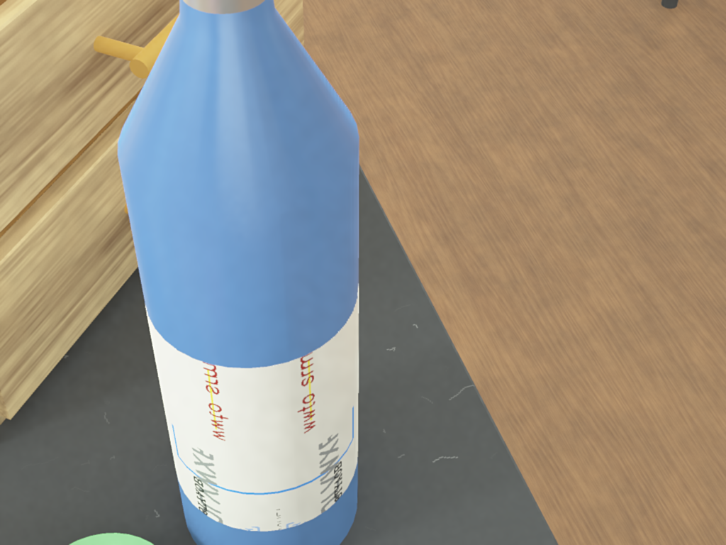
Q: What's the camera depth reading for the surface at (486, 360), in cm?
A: 145.3 centimetres
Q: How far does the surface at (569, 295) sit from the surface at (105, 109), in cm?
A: 102.3 centimetres
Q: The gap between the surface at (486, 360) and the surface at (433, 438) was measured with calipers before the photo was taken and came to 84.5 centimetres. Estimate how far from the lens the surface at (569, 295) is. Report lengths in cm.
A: 153.3 centimetres
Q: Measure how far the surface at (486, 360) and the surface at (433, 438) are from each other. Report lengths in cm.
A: 84.5 centimetres
